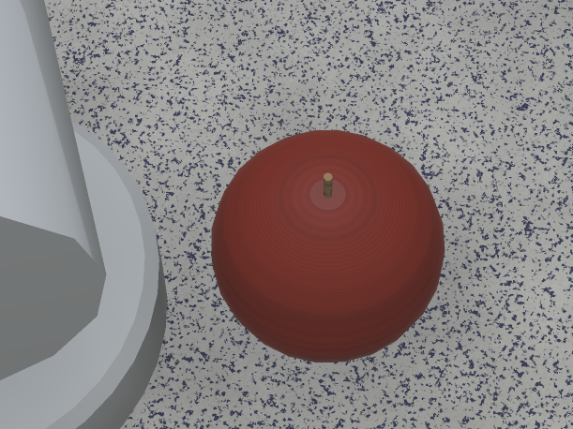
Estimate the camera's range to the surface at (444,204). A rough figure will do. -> 51 cm
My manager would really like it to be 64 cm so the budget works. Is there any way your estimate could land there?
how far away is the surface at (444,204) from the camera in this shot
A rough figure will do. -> 51 cm
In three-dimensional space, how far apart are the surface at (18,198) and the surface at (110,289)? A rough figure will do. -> 12 cm
